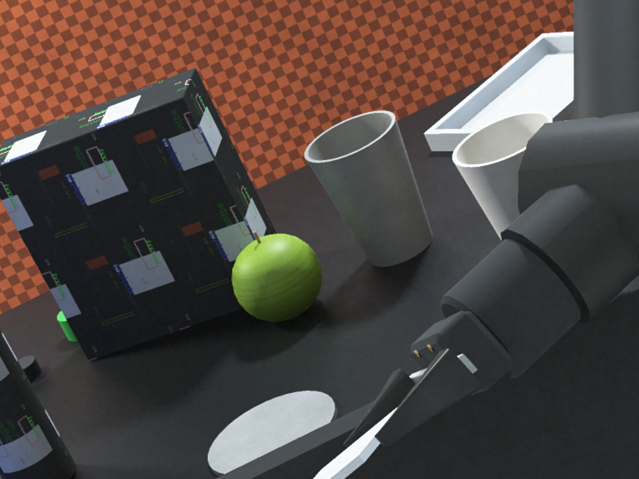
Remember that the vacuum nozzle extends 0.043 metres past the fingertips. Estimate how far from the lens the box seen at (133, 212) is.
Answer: 1.74 metres
